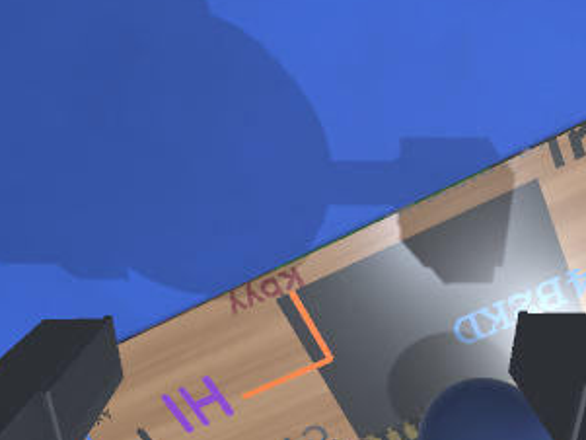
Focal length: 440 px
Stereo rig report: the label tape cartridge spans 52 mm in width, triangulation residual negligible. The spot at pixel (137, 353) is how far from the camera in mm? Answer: 149
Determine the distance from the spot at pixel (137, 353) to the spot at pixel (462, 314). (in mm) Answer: 109
